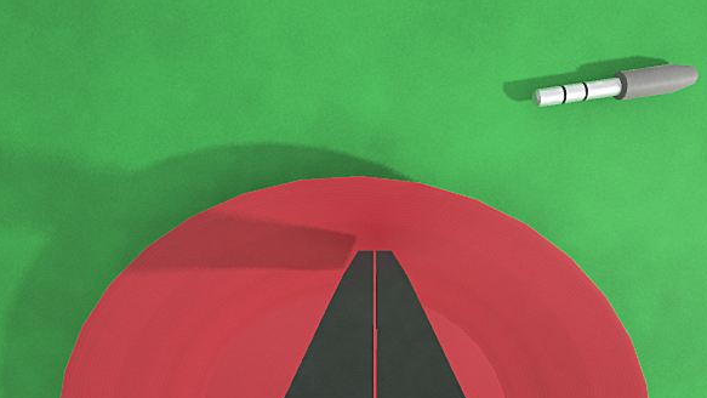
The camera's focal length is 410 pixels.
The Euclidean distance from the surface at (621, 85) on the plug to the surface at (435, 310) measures 4.2 inches.
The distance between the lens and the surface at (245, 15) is 5.9 inches.
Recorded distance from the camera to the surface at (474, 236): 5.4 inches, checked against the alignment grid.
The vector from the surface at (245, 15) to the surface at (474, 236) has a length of 4.2 inches.
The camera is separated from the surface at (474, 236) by 5.4 inches.
